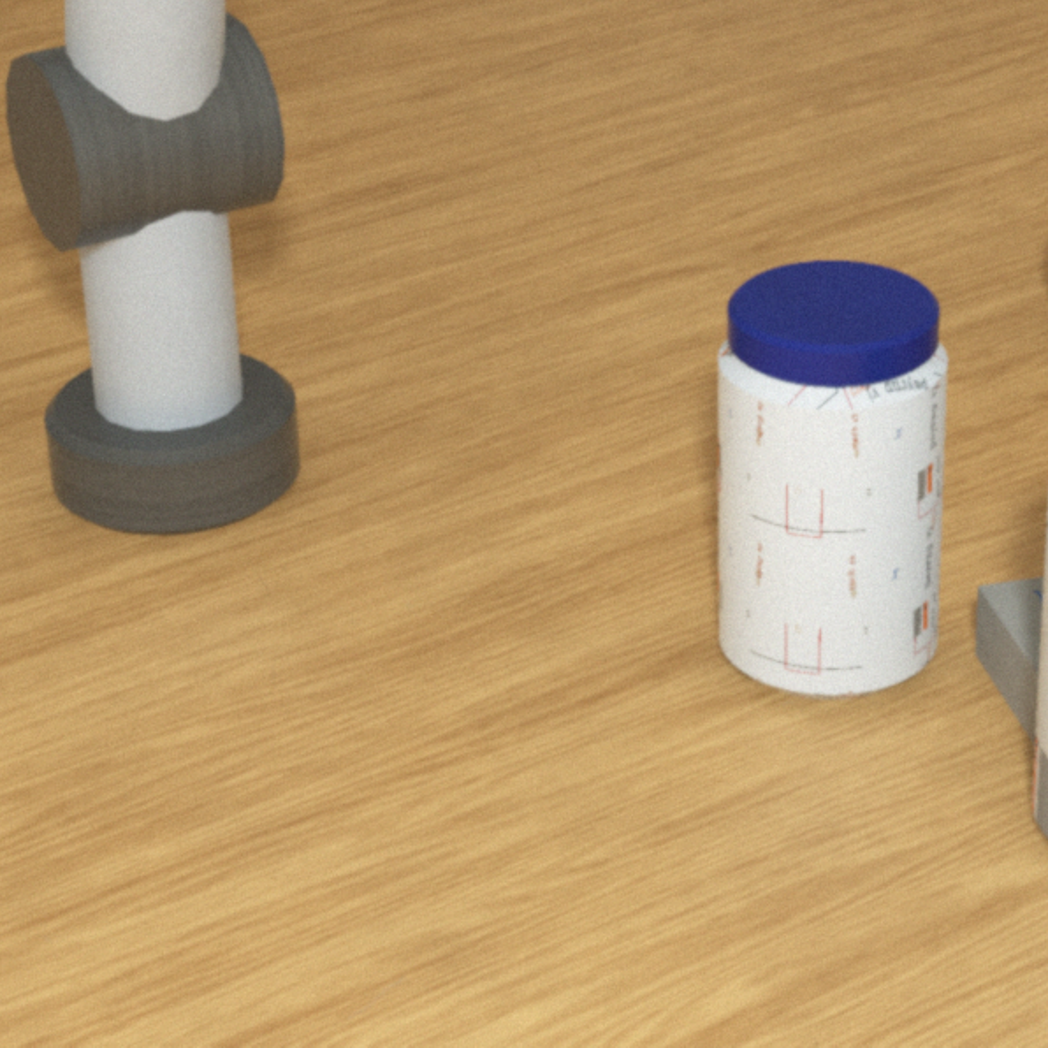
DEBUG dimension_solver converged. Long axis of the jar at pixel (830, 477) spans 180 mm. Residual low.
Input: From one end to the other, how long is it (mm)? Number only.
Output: 180
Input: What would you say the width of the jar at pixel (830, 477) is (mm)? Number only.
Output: 89
